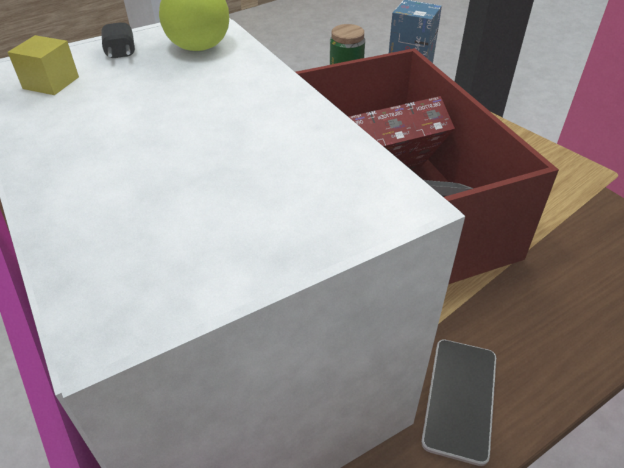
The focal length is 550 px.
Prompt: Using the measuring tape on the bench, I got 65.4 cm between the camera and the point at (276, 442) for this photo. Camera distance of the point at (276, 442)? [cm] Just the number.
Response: 65.4

